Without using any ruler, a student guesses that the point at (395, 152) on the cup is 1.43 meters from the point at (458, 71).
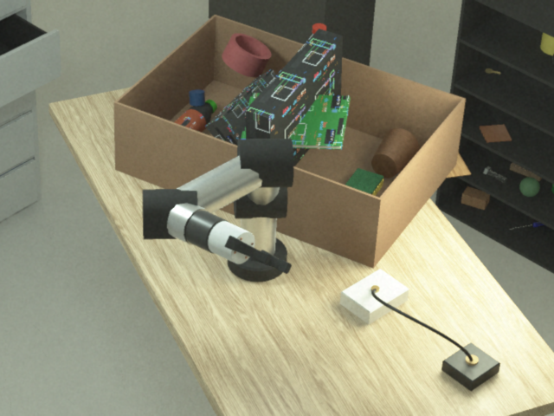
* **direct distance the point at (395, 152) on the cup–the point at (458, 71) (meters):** 1.26
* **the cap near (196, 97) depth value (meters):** 3.52
